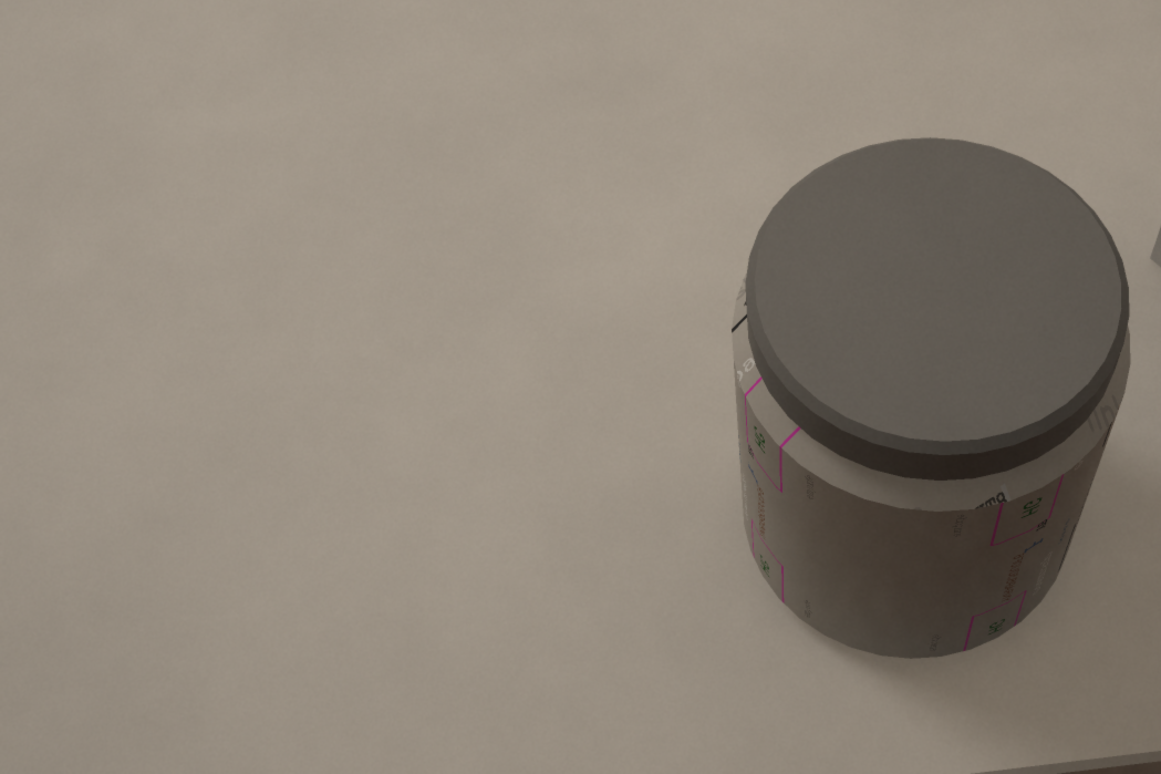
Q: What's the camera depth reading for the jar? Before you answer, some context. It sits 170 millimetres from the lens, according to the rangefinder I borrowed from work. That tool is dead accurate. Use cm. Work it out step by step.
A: Depth = 17.0 cm, as given
There's nothing to calculate: the depth is 17.0 cm.
